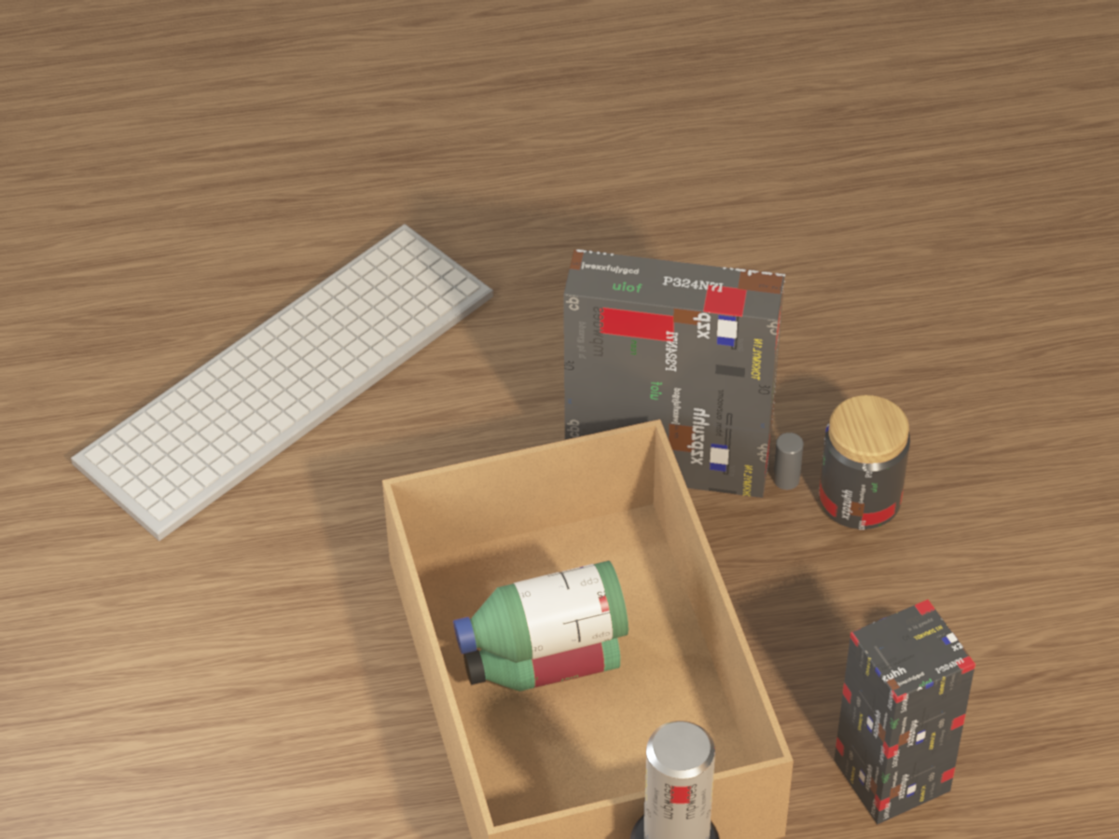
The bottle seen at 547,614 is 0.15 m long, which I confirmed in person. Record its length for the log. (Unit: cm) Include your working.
Actual size = 15.0 cm (your figure)
So the length is 15.0 cm.
